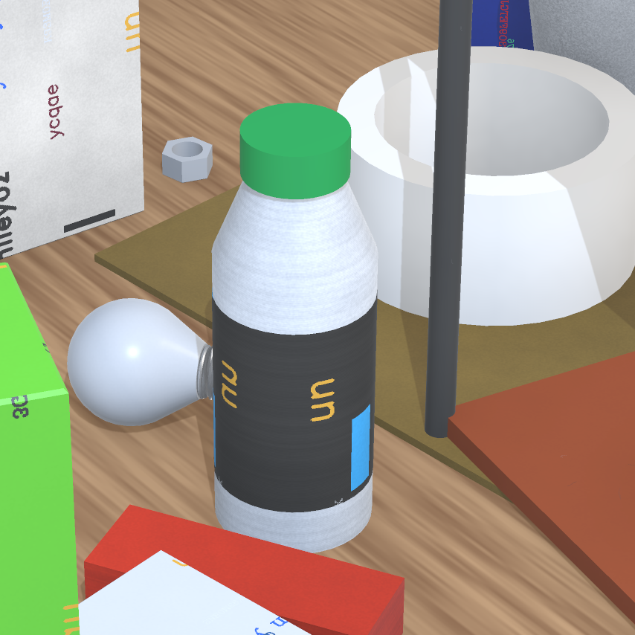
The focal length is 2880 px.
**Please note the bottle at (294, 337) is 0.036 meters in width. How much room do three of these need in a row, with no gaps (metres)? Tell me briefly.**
Going by the figure you gave, it's 0.108 meters.

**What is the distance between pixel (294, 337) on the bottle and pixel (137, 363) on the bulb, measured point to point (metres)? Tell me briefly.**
The distance from pixel (294, 337) on the bottle to pixel (137, 363) on the bulb is 0.067 meters.

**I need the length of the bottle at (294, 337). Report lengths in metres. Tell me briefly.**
The span of the bottle at (294, 337) along its longest direction is 0.103 meters.

